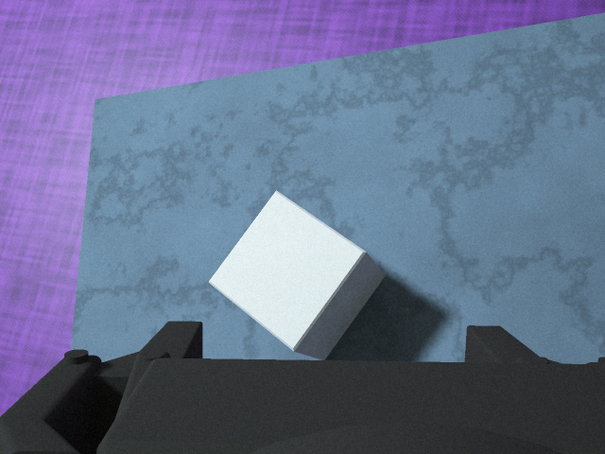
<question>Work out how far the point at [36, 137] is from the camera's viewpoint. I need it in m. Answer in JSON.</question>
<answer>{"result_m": 0.345}</answer>
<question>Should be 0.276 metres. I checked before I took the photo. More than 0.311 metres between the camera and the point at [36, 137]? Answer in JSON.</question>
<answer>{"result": false}</answer>
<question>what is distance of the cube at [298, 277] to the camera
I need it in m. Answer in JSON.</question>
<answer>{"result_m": 0.183}</answer>
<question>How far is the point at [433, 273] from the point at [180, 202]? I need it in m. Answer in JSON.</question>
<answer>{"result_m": 0.103}</answer>
